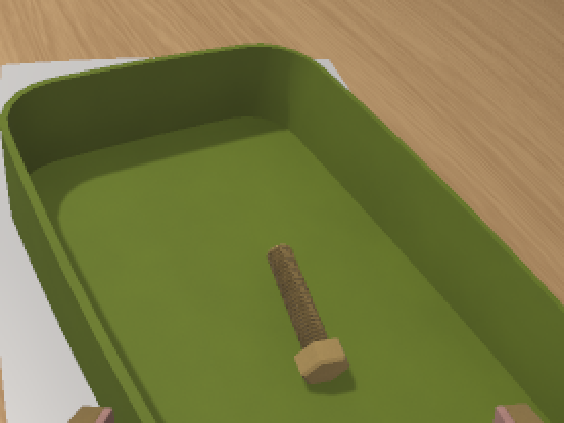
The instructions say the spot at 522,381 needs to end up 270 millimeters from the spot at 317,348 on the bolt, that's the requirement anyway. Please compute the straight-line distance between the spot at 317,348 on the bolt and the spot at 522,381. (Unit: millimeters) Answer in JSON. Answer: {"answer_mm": 104}
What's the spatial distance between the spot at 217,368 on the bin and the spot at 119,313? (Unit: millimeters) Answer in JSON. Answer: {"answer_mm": 47}
